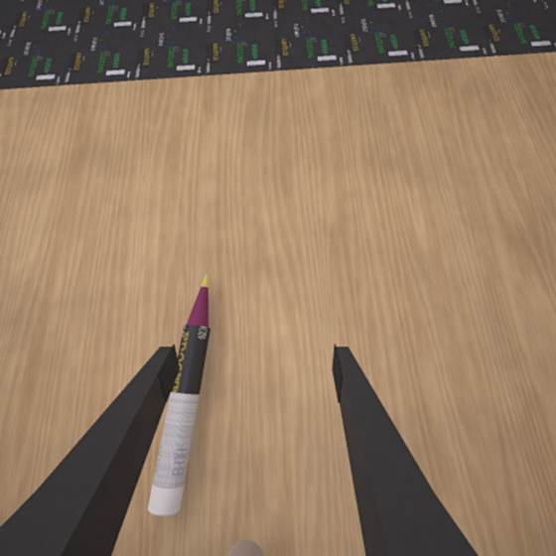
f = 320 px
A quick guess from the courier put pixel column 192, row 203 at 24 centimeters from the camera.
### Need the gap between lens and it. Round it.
Roughly 27 centimeters

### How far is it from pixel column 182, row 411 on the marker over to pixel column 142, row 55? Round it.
Roughly 149 centimeters

